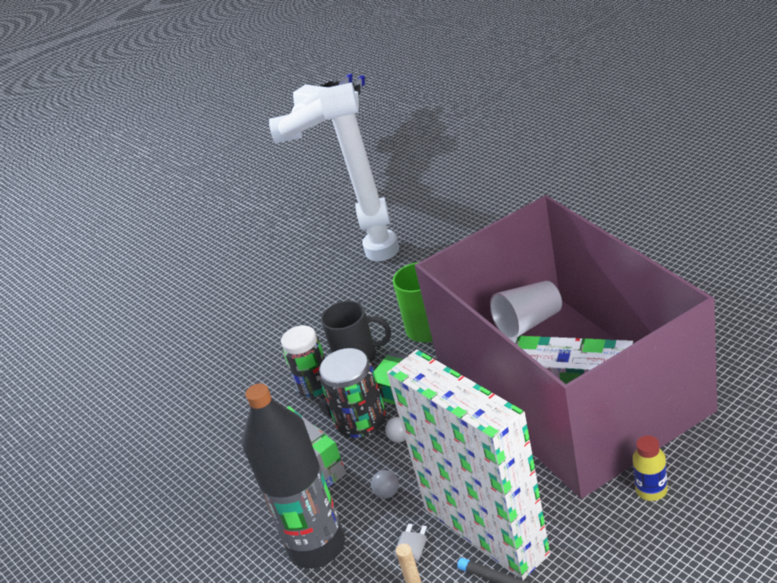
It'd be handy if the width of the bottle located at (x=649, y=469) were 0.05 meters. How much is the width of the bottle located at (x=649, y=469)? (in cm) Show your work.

Depth ~ 145.6 cm
Opposite edges: (634, 469), (666, 467)
Size in pixels = sqrt((666 - 634)**2 + (469 - 467)**2) = 32 px
Focal length ~ 1060 px
Actual size = depth * size in pixels / focal length = 145.6 * 32 / 1060 = 4.4 cm
